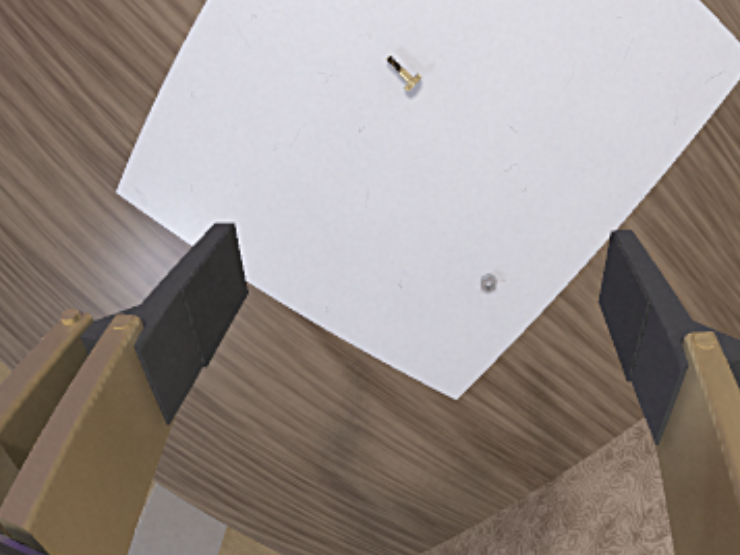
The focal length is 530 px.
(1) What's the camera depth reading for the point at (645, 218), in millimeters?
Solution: The point at (645, 218) sits 386 mm from the camera.
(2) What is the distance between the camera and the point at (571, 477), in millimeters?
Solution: The depth at the point at (571, 477) is 649 mm.
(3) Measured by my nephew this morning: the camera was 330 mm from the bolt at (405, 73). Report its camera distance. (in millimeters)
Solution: The bolt at (405, 73) has a depth from the camera of 330 mm.
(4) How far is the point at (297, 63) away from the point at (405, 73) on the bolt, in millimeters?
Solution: The vector from the point at (405, 73) on the bolt to the point at (297, 63) has a length of 76 mm.
